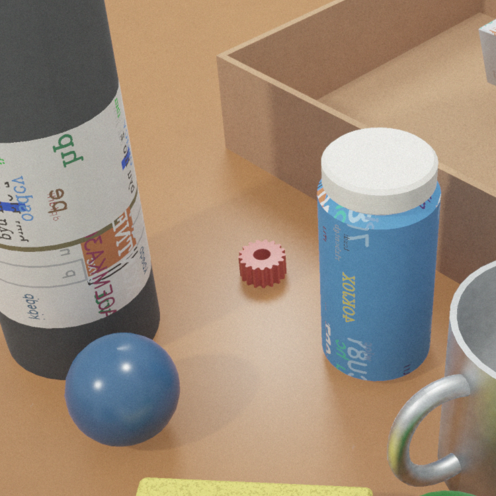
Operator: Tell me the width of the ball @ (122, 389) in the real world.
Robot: 5.5 cm
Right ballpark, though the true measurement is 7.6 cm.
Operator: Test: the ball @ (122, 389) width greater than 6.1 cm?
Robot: yep
